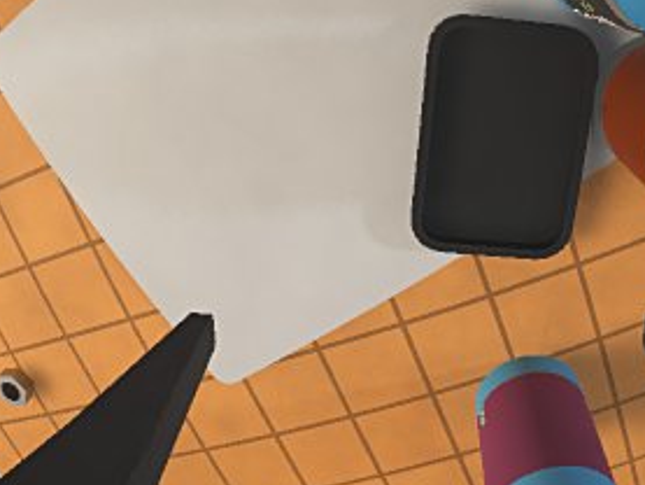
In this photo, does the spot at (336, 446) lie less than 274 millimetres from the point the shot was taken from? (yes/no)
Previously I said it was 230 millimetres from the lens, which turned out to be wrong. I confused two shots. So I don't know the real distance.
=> no
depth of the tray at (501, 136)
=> 272 millimetres
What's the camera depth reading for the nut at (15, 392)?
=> 365 millimetres
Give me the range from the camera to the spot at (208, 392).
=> 347 millimetres
